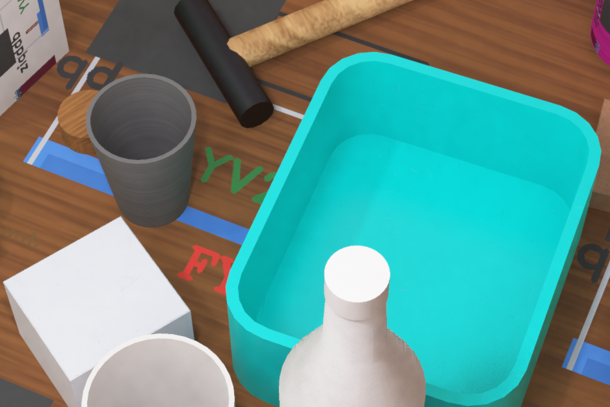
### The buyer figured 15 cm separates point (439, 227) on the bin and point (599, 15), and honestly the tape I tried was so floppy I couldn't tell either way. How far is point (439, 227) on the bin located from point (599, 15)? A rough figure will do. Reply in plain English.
From point (439, 227) on the bin to point (599, 15) it is 20 cm.

